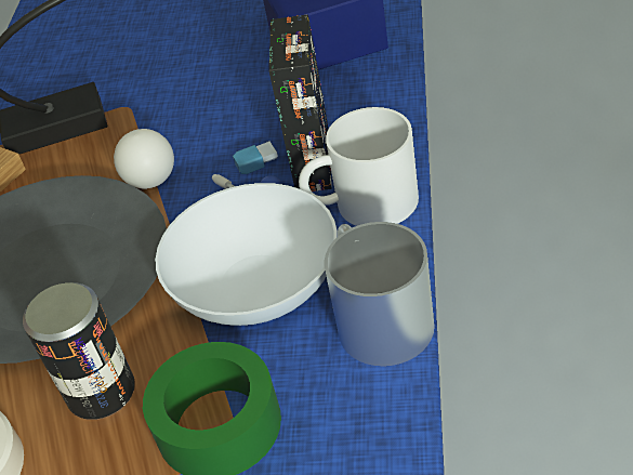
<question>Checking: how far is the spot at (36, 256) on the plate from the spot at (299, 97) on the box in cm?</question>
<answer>33.5</answer>
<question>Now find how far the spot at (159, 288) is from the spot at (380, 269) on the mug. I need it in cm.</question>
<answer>23.5</answer>
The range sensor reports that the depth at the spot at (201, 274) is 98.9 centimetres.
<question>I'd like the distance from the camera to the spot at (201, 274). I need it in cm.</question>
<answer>98.9</answer>
